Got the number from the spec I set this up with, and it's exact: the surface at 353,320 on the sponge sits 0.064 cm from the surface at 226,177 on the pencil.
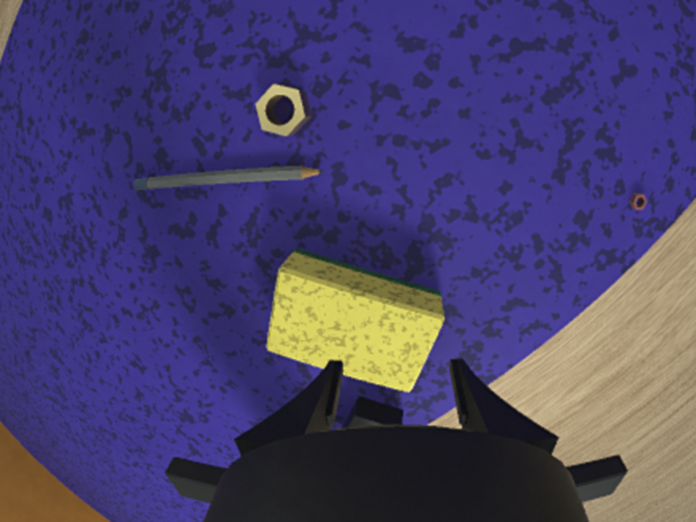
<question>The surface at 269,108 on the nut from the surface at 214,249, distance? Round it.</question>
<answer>10 cm.</answer>
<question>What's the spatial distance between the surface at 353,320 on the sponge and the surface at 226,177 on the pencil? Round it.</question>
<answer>About 11 cm, going by the photo. Is 0.064 cm a typo?</answer>
